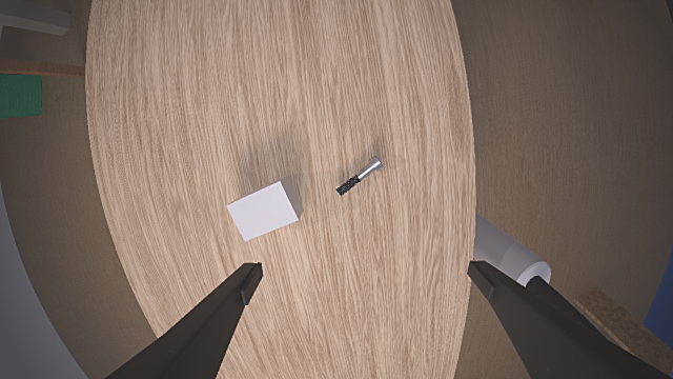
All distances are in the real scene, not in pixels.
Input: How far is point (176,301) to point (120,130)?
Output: ~316 millimeters
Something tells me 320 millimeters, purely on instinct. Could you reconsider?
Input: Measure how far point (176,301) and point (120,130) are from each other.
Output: ~316 millimeters
